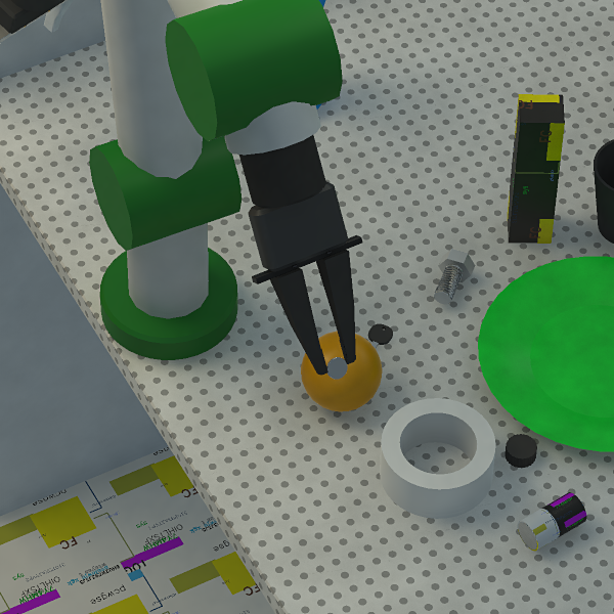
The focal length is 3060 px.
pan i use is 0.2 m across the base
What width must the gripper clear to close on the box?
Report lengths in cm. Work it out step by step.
Distance ≈ 314.8 cm
Edges: (512, 166), (559, 171)
Apparent size = √((559 − 512)² + (171 − 166)²) = 47 px
Physical size = distance × apparent size / focal length = 314.8 × 47 / 3060 = 4.8 cm
